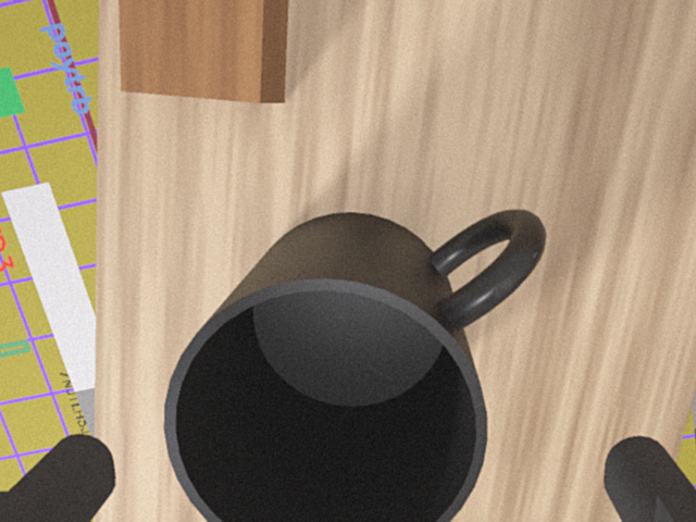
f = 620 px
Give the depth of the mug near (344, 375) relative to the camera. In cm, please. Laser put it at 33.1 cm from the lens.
33.1 centimeters
